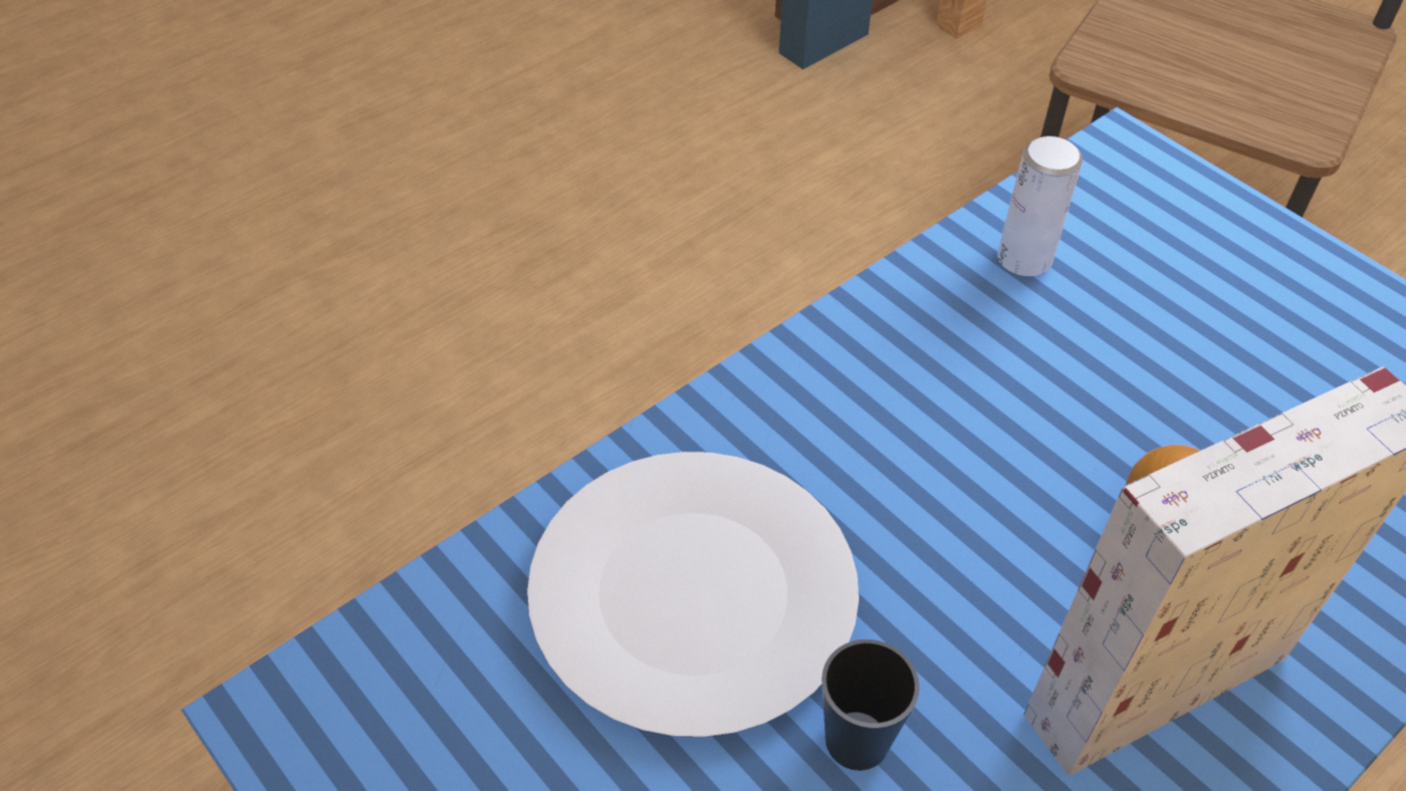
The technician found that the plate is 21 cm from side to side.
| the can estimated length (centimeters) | 11.2 |
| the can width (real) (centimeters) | 4.2 |
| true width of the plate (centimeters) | 21 |
